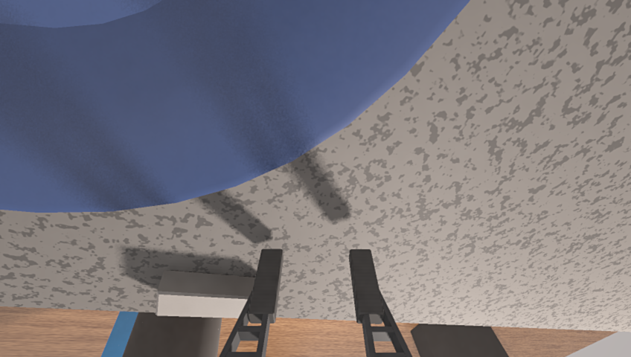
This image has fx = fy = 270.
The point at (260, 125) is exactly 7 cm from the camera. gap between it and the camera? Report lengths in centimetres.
7

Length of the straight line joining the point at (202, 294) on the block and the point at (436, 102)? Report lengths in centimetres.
12

